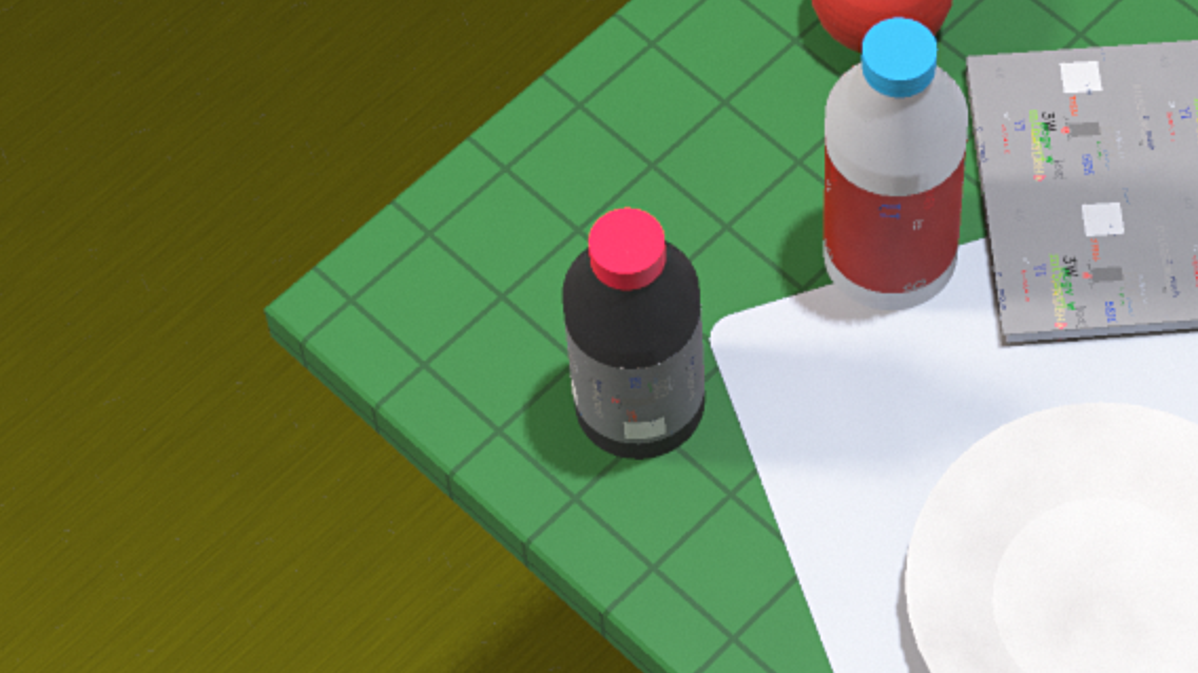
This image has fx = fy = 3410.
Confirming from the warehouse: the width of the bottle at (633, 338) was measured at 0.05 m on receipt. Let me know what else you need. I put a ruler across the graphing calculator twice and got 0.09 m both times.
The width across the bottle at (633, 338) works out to 0.05 m.
